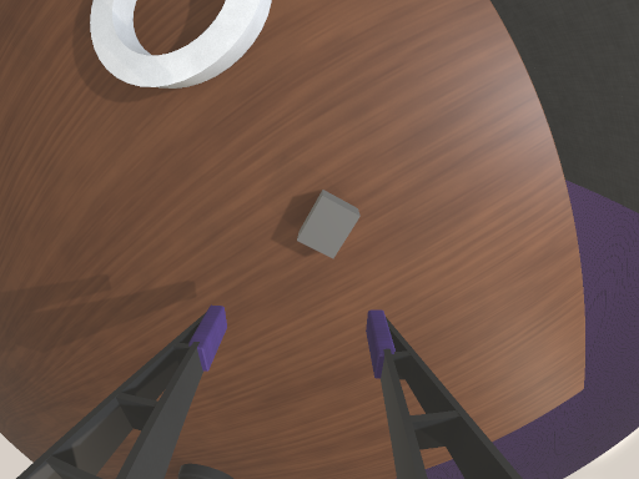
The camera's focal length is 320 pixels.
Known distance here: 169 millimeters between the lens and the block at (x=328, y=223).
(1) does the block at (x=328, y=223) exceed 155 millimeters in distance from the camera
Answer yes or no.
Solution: yes
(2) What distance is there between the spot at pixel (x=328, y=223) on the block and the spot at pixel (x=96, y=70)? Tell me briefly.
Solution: Straight line: 180 millimeters.
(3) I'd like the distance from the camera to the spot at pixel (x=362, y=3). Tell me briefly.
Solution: Depth: 133 millimeters.
